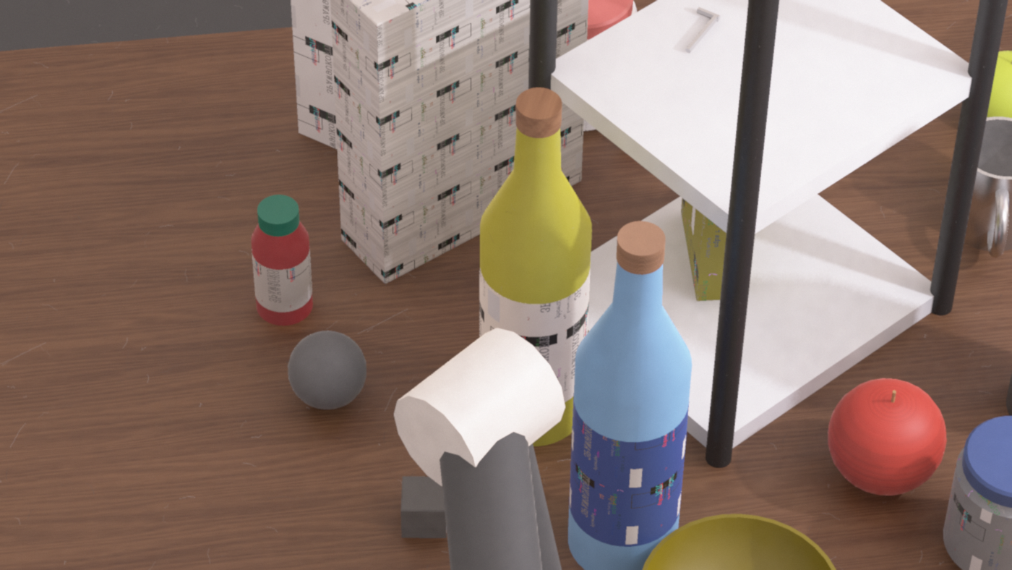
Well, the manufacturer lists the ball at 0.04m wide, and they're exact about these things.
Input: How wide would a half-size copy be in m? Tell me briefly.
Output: That would be 0.02m.
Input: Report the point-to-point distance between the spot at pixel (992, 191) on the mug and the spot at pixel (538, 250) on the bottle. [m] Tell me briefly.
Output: Straight line: 0.3m.
